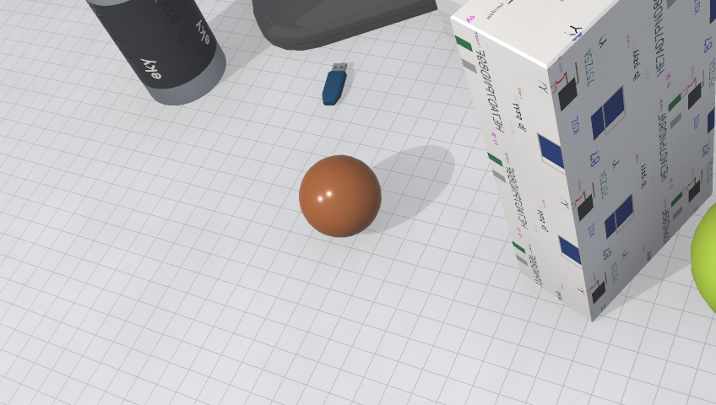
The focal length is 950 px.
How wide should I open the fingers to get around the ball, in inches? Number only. 1.5
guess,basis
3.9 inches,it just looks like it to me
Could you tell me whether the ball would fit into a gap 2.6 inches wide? yep
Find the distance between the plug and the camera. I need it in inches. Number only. 20.6
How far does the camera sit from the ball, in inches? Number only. 17.2
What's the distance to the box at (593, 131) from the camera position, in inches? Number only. 12.5
